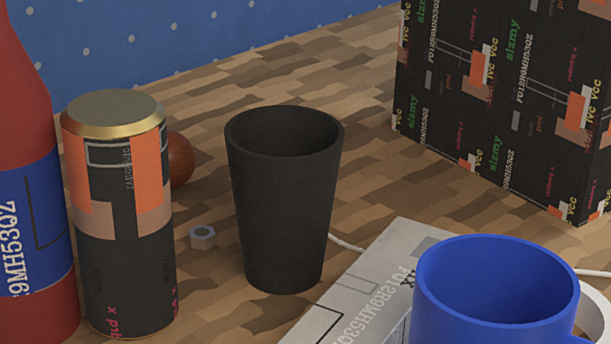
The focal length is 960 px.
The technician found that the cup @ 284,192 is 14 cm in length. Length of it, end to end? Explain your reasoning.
Physical span = 14.0 cm, as given
So the length is 14.0 cm.
